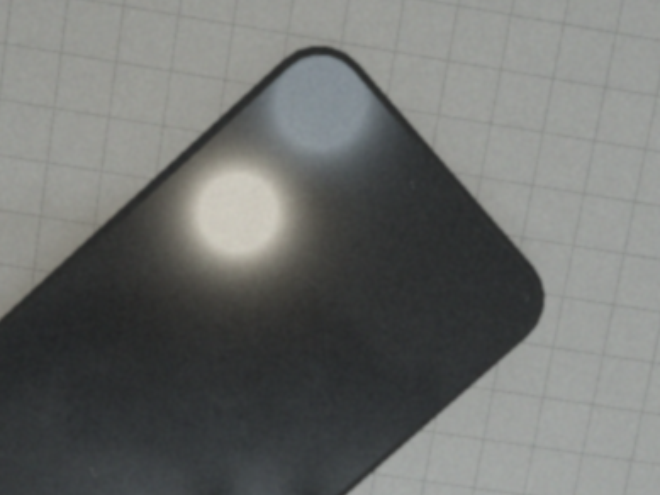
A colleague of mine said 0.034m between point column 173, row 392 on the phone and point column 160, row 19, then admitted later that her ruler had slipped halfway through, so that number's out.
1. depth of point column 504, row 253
About 0.145m.
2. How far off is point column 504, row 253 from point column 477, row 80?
About 0.034m.
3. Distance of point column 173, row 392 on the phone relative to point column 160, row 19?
About 0.07m.
